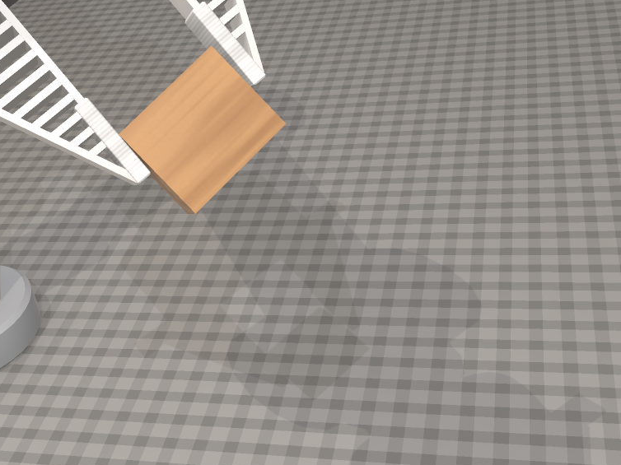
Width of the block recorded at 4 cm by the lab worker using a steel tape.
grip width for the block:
4 cm
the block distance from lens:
29 cm
